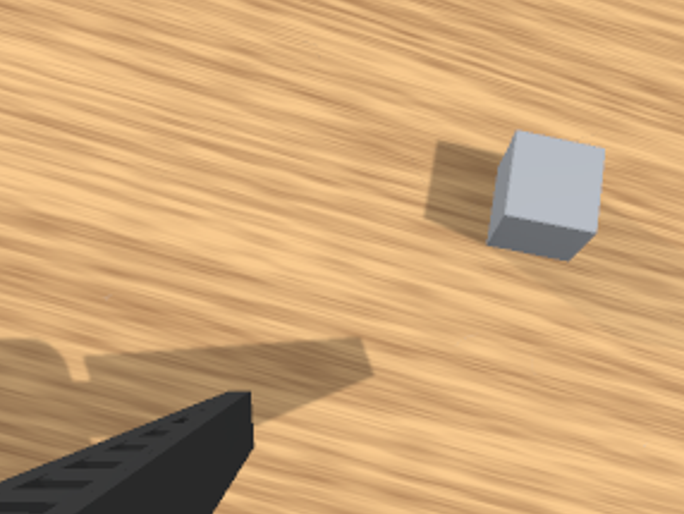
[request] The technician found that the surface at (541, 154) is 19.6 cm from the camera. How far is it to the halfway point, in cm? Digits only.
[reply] 9.8
